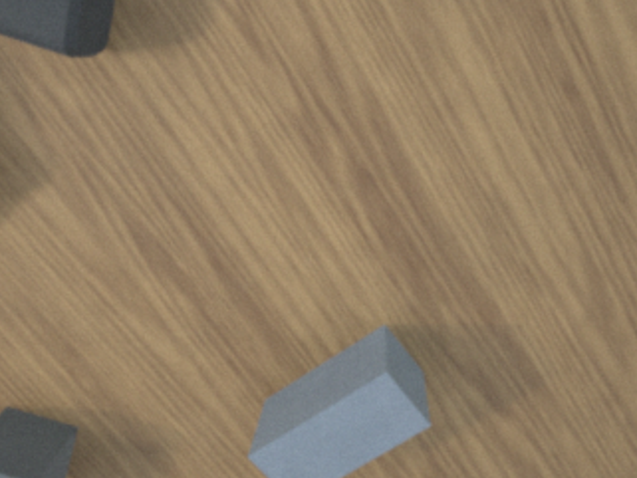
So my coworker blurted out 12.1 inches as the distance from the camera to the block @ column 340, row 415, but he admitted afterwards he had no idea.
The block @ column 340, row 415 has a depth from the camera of 8.4 inches.
